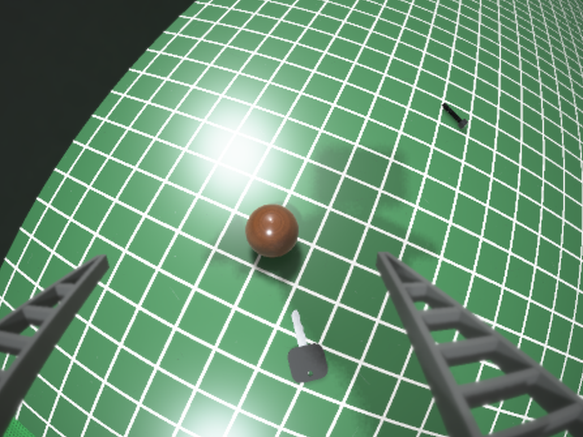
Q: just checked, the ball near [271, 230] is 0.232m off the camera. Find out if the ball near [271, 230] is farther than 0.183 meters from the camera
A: Yes
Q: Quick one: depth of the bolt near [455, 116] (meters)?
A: 0.317 meters
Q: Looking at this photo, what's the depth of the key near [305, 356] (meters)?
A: 0.236 meters
